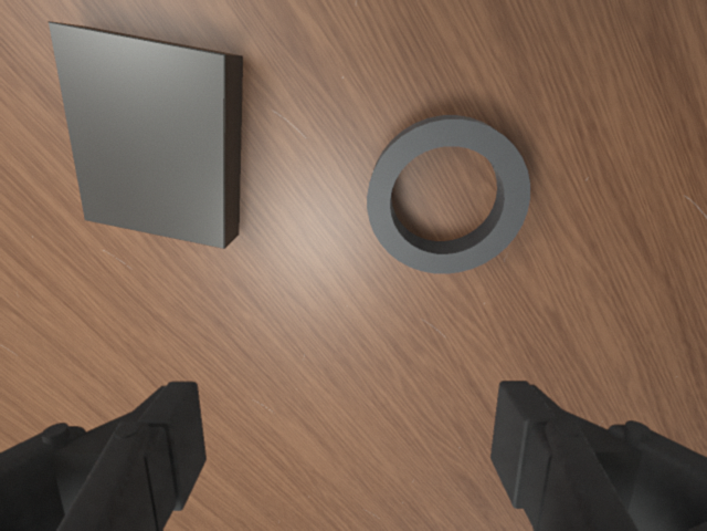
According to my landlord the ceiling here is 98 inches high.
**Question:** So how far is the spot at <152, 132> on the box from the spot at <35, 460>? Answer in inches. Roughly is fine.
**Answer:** Roughly 9 inches.

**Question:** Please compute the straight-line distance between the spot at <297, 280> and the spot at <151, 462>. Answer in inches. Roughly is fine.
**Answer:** Roughly 10 inches.

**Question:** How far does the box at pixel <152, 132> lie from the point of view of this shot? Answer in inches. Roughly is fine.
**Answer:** Roughly 10 inches.

